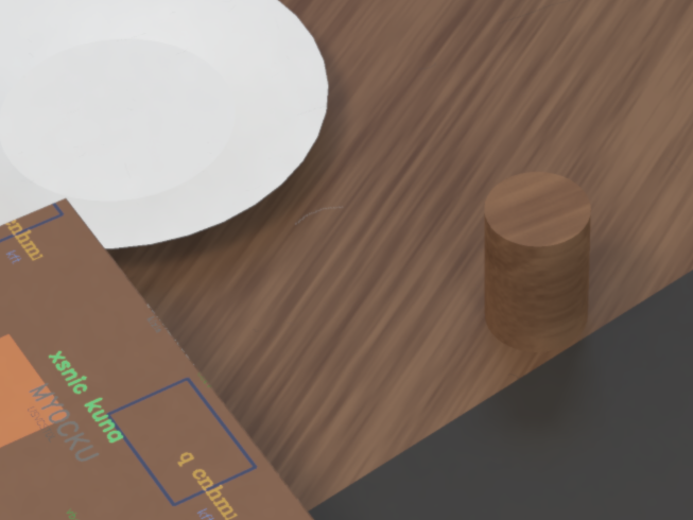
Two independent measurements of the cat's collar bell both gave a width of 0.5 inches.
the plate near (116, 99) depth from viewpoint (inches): 45.5
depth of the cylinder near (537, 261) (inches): 41
